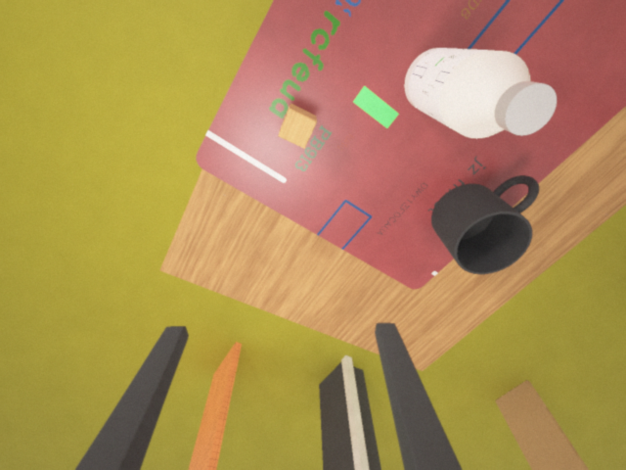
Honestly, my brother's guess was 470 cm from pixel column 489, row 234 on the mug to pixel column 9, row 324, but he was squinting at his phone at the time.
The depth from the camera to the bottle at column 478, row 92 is 21 cm.
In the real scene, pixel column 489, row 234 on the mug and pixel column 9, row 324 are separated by 250 cm, point to point.
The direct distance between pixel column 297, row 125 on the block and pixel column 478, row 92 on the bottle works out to 17 cm.
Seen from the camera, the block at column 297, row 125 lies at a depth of 32 cm.
